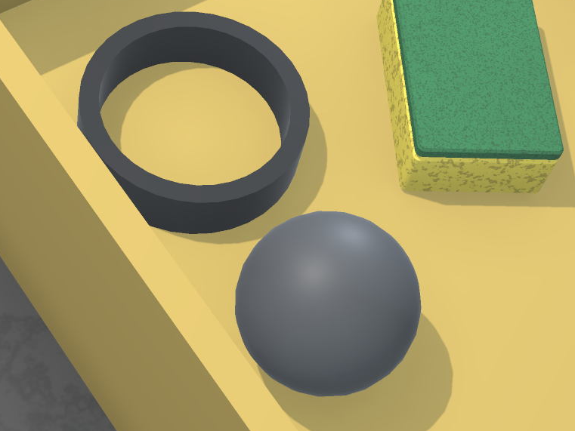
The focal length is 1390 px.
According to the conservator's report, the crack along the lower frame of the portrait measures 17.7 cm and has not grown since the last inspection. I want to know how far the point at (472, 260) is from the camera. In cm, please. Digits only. 55.9
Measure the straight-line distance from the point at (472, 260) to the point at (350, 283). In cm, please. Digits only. 10.4
